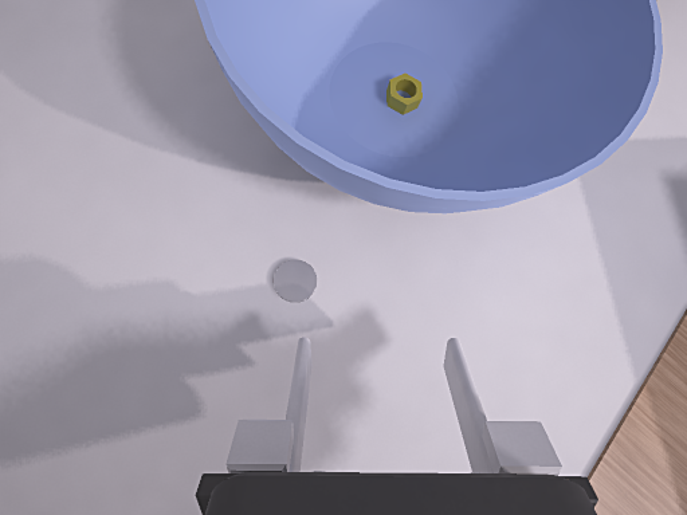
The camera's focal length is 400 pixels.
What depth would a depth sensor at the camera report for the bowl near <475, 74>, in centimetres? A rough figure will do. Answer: Approximately 21 cm.
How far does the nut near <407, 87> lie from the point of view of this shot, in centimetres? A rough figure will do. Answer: Approximately 20 cm.
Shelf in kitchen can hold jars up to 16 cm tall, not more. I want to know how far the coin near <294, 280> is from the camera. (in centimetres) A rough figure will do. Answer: Approximately 17 cm.
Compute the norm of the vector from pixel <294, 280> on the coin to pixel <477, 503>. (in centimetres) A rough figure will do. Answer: Approximately 11 cm.
